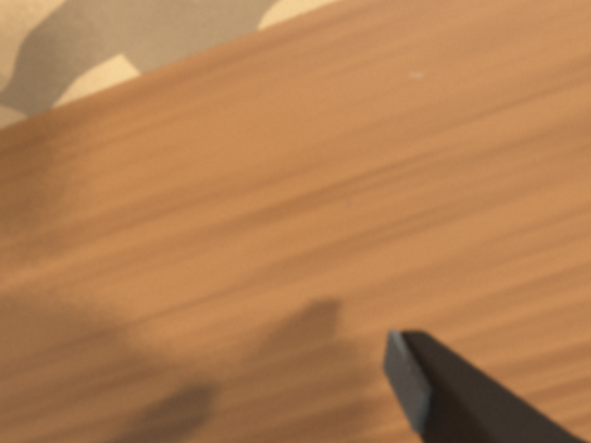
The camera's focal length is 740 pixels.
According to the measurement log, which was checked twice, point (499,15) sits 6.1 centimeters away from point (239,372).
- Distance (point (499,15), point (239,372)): 6.1 centimeters
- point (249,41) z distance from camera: 9.2 centimeters
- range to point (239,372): 11.3 centimeters
